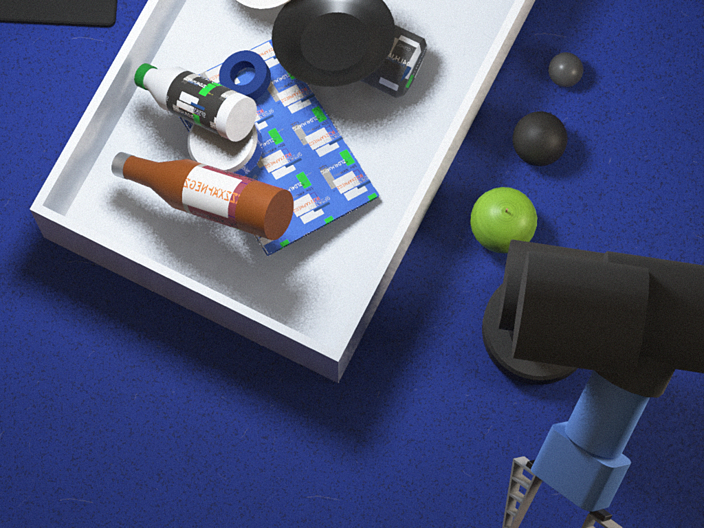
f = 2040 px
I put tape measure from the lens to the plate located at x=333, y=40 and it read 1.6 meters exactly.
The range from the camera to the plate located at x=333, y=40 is 1.6 meters.
